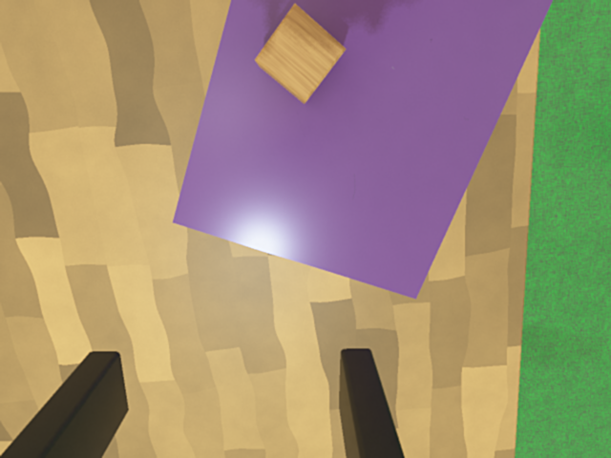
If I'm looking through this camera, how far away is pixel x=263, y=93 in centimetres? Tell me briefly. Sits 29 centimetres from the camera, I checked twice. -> The depth at pixel x=263, y=93 is 29 centimetres.
